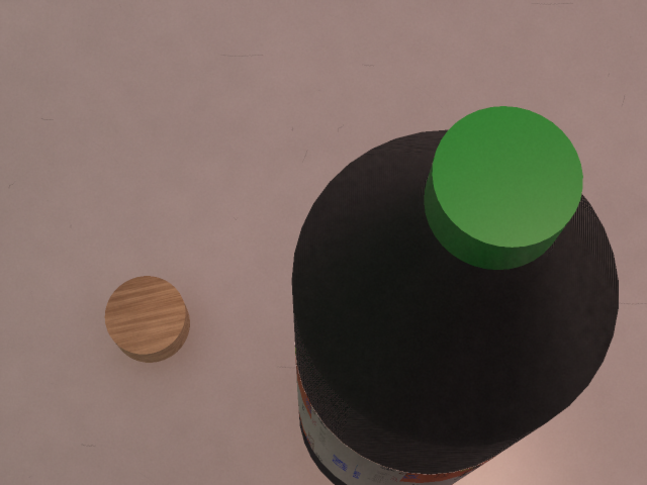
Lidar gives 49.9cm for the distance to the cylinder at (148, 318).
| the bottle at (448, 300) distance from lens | 23.7cm |
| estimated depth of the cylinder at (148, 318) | 49.9cm |
